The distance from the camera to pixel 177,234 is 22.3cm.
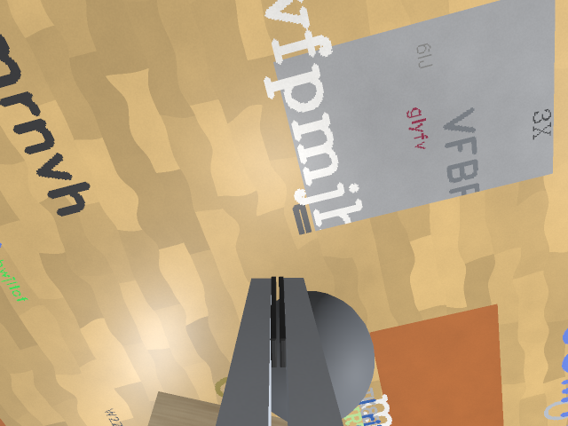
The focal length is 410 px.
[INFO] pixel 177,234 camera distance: 22.3cm.
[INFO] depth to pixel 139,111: 19.6cm.
